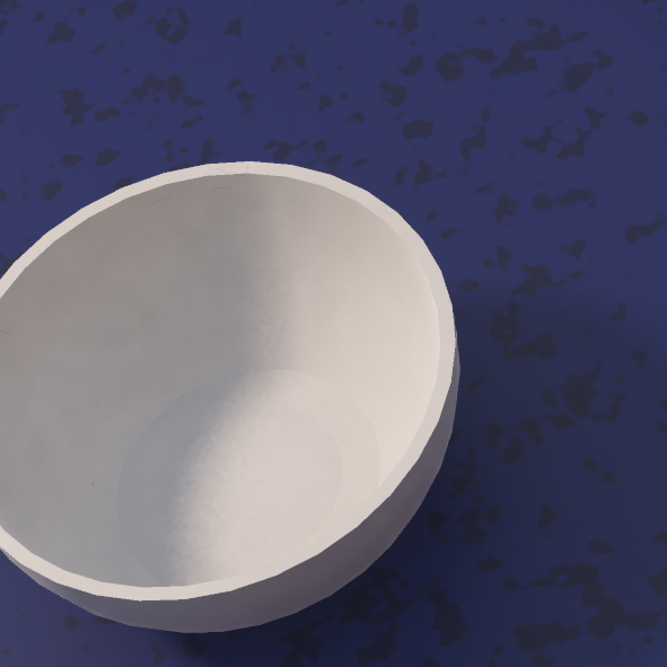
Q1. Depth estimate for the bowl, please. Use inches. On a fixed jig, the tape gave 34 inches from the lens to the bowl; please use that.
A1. 34 inches

